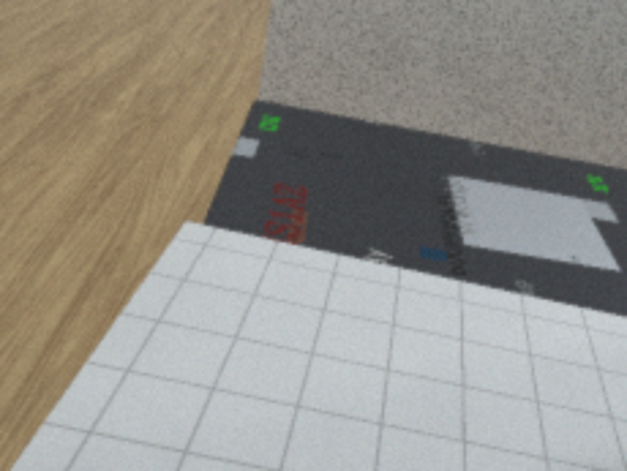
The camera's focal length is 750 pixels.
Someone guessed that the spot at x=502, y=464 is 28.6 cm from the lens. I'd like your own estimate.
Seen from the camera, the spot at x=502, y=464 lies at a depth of 25.6 cm.
